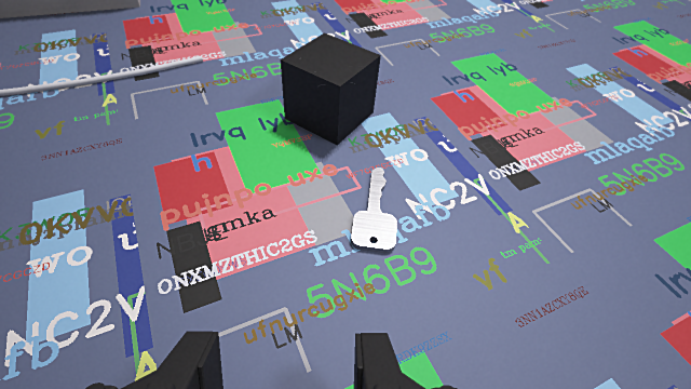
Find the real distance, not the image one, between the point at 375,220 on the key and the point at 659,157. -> 190 mm
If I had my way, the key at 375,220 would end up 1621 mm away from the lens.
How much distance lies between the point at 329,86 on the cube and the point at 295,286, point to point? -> 106 mm
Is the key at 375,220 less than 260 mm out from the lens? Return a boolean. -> true
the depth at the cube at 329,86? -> 212 mm
